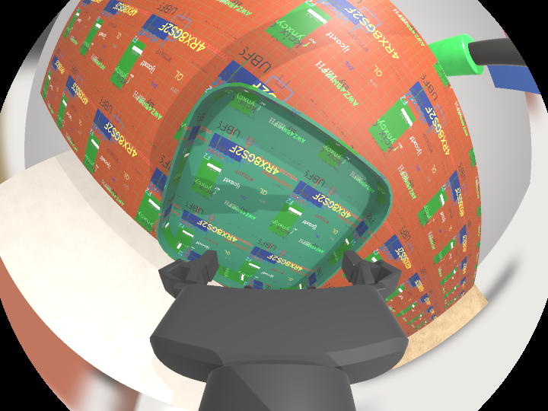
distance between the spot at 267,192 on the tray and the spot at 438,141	31 cm
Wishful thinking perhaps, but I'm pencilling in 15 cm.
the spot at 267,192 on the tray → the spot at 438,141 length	31 cm
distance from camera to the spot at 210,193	25.3 cm
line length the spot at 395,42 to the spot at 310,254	38 cm
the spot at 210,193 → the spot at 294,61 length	21.6 cm
